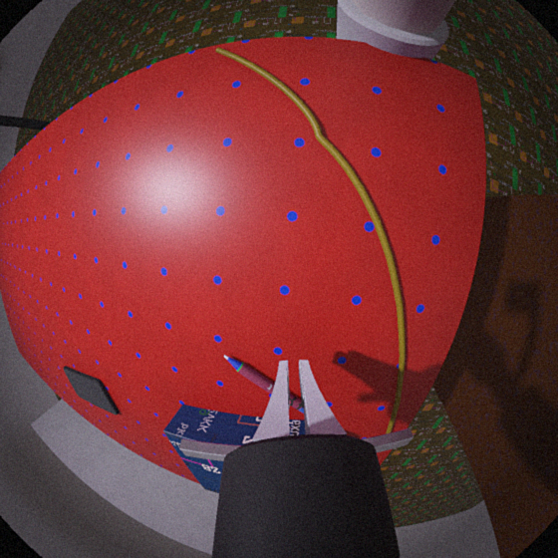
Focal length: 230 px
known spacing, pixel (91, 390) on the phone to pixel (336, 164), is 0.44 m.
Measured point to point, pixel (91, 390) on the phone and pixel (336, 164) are 0.44 m apart.
